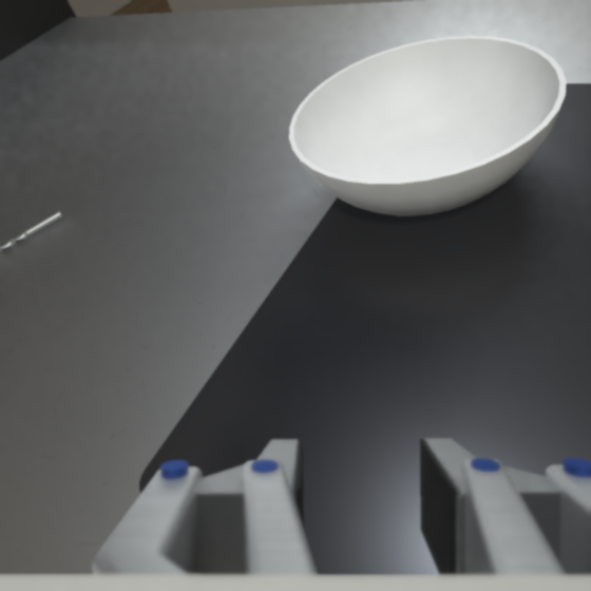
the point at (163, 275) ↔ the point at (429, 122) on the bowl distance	21.8 cm.
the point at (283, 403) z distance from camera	25.6 cm.
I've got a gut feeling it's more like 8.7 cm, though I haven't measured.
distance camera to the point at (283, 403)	25.6 cm.
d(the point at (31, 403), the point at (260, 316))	14.7 cm.
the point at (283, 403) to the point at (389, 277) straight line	9.6 cm.
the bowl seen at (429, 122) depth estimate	36.8 cm.
